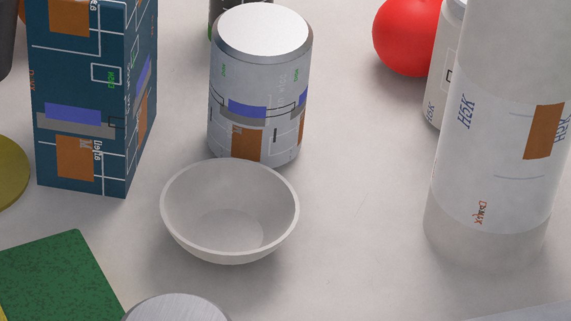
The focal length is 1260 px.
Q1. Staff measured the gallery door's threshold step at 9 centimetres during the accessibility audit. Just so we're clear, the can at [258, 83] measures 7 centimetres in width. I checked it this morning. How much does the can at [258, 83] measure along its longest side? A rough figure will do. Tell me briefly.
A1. Along its longest axis, the can at [258, 83] measures 11 centimetres.

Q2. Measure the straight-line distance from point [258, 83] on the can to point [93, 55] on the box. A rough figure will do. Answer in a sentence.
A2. The direct distance between point [258, 83] on the can and point [93, 55] on the box works out to 12 centimetres.

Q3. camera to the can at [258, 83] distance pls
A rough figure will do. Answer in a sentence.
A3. The camera sees the can at [258, 83] at a depth of 87 centimetres.

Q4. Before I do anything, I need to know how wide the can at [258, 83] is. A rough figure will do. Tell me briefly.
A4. For the can at [258, 83], the width is 7 centimetres.

